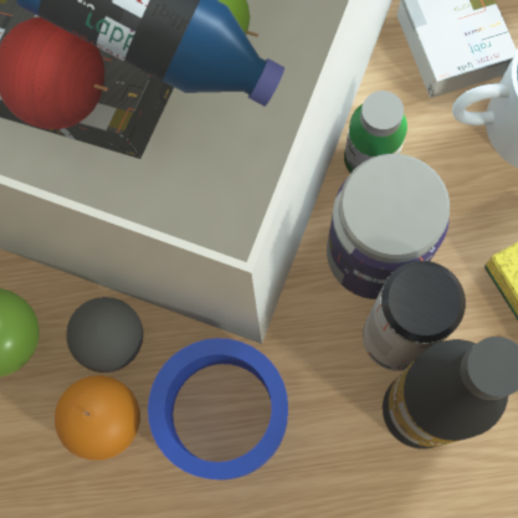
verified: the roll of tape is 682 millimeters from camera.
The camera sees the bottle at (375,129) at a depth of 663 millimeters.
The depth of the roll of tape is 682 millimeters.
